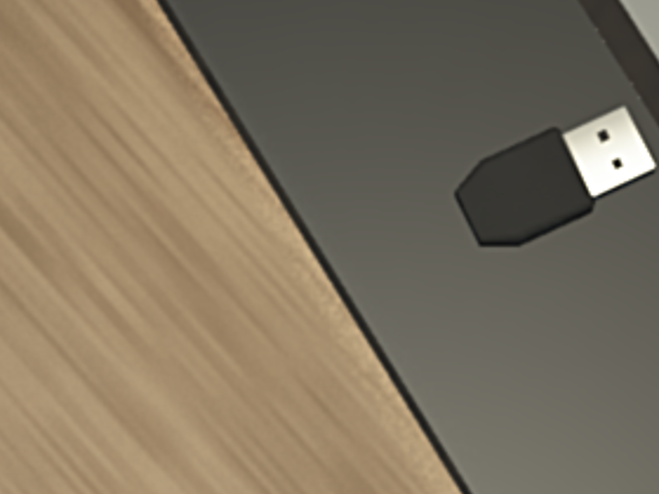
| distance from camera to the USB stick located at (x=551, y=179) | 630 millimeters |
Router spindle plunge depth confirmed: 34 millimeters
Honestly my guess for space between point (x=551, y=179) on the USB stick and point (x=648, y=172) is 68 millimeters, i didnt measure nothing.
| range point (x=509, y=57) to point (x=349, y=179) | 35 millimeters |
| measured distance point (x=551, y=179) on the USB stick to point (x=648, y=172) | 17 millimeters |
